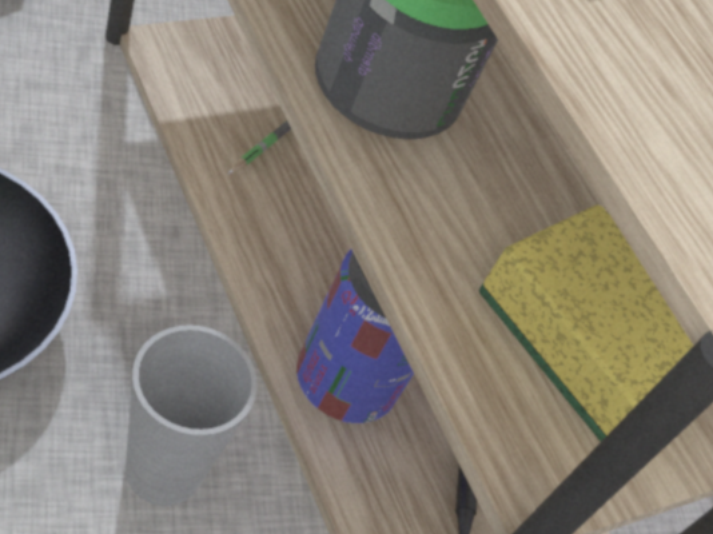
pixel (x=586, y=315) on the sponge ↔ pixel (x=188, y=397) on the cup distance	24 centimeters
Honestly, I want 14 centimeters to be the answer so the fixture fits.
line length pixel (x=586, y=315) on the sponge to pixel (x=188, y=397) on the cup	24 centimeters
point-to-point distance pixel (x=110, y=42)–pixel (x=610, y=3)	50 centimeters
